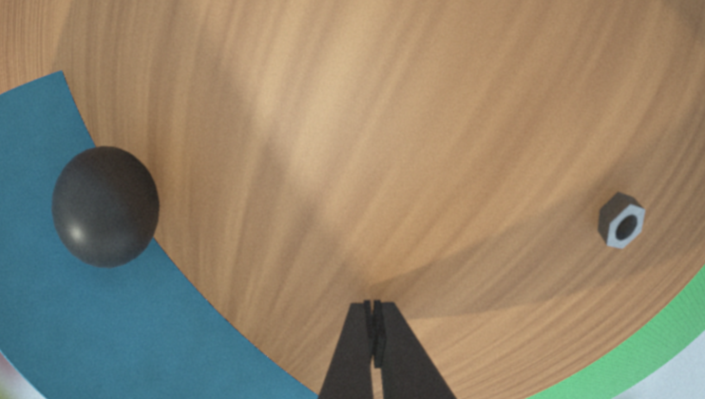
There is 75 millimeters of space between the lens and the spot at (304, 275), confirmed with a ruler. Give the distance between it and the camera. 75 millimeters
